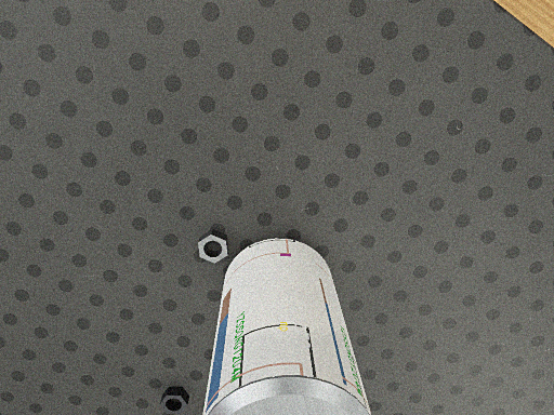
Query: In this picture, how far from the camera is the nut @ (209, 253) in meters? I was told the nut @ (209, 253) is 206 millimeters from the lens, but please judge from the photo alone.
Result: 0.261 meters.
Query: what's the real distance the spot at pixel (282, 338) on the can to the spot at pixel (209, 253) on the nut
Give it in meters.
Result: 0.101 meters.
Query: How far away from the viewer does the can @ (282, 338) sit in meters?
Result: 0.172 meters.
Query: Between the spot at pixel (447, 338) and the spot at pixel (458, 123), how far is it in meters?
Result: 0.143 meters.
